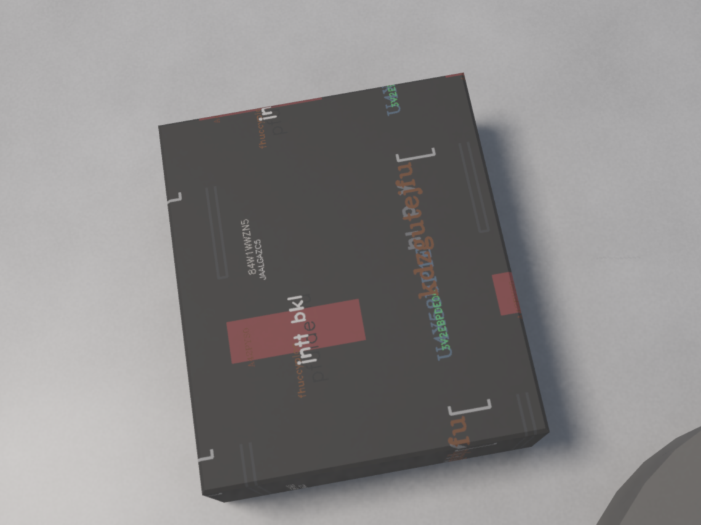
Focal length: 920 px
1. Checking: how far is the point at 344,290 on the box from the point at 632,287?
2.8 inches
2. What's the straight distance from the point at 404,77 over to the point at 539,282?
2.5 inches
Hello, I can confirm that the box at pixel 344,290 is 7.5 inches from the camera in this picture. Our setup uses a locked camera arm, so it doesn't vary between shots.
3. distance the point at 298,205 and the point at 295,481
2.3 inches
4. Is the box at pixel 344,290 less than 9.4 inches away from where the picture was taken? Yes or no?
Yes
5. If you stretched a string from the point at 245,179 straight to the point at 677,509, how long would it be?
4.3 inches
